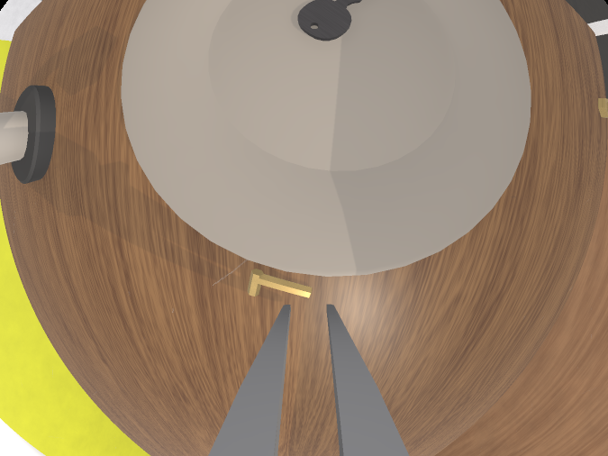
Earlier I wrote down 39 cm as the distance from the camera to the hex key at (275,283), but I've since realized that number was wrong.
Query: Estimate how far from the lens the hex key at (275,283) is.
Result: Roughly 12.5 cm
